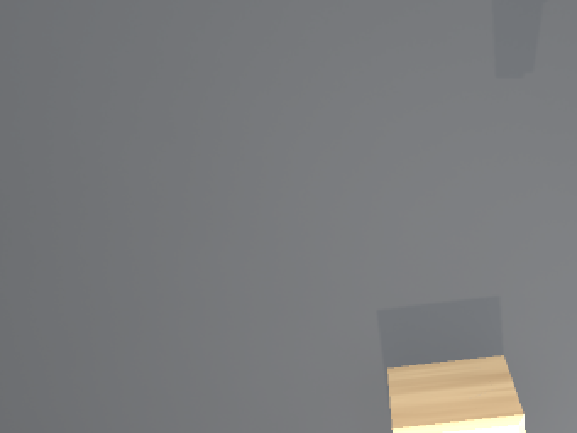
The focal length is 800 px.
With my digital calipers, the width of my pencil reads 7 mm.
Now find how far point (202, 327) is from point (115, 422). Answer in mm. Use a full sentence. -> The direct distance between point (115, 422) and point (202, 327) works out to 39 mm.
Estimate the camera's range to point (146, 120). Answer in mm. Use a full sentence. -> Measured from the camera, point (146, 120) is 190 mm away.
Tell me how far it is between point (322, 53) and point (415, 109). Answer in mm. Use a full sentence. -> The 3D distance between point (322, 53) and point (415, 109) comes to 24 mm.
